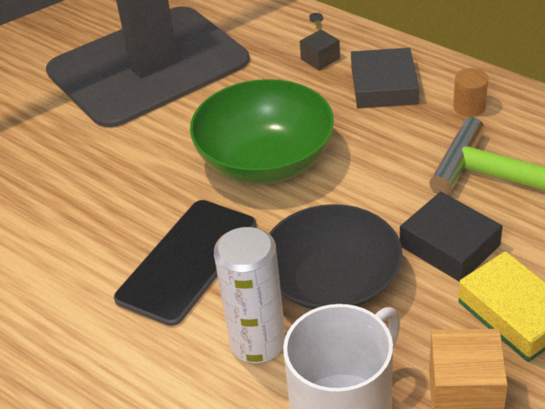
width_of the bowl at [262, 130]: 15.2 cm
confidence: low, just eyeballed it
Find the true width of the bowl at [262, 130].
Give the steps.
Distance from the camera ~ 110.1 cm
Edges: (190, 131), (332, 131)
Size in pixels = 332 - 190 = 142 px
Focal length ~ 990 px
True size = distance from the camera * size in pixels / focal length = 110.1 * 142 / 990 = 15.8 cm
